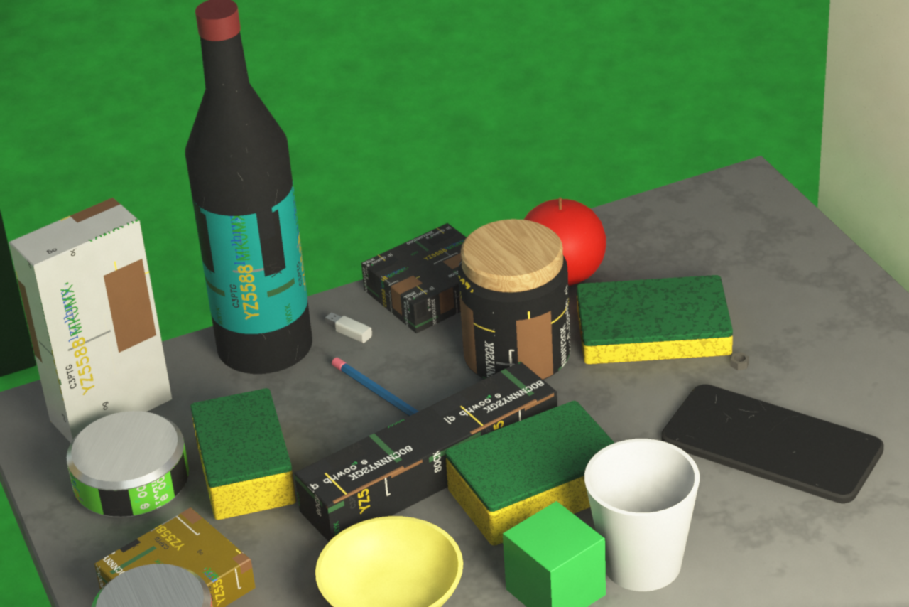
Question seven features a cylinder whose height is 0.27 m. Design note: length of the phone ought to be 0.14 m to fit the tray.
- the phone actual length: 0.15 m
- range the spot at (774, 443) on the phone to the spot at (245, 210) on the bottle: 0.42 m
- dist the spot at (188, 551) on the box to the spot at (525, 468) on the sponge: 0.24 m
